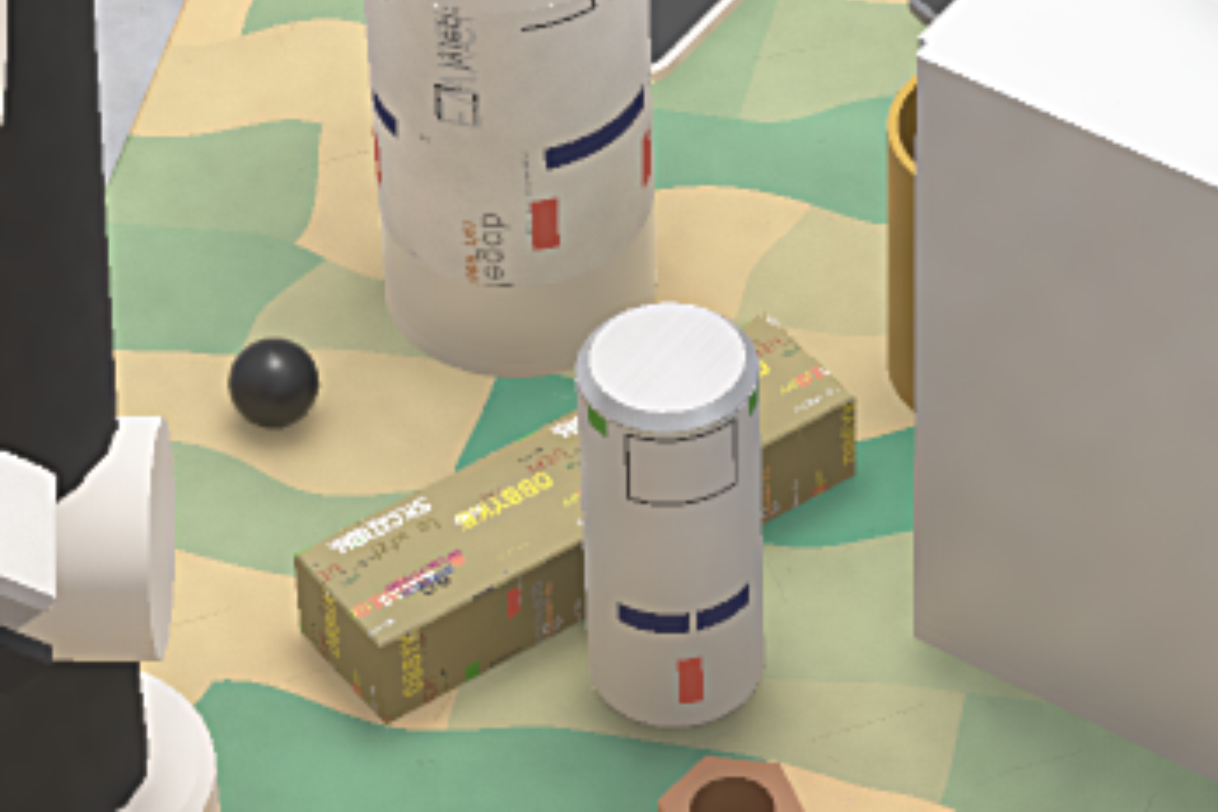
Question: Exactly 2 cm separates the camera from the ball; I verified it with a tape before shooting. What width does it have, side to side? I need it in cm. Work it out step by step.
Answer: 2 cm can't be right, so I'll go by the picture.
Depth: about 196.5 cm
Edges: (243, 414), (307, 350)
Size in pixels = sqrt((307 - 243)^2 + (414 - 350)^2) = 91 px
Focal length: about 6280 px
Physical size = depth * size in pixels / focal length = 196.5 * 91 / 6280 = 2.8 cm
